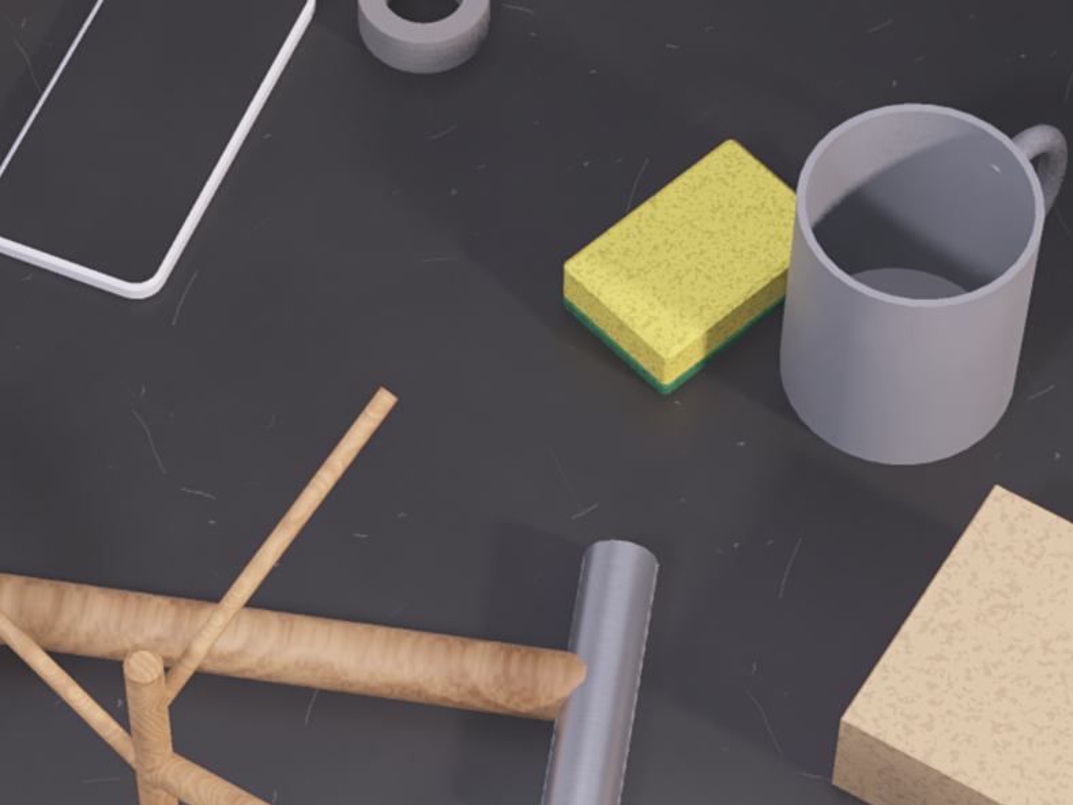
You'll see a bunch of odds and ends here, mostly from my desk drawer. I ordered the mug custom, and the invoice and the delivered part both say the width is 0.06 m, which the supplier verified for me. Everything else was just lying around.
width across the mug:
0.06 m
